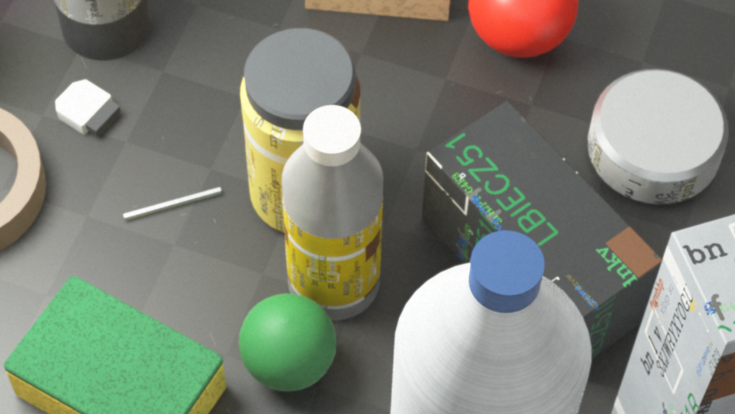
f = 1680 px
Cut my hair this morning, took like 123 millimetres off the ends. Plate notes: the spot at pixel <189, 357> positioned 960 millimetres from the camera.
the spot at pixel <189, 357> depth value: 960 millimetres
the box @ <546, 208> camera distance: 970 millimetres
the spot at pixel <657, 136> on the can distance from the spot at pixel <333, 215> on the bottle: 244 millimetres
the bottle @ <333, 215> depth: 914 millimetres
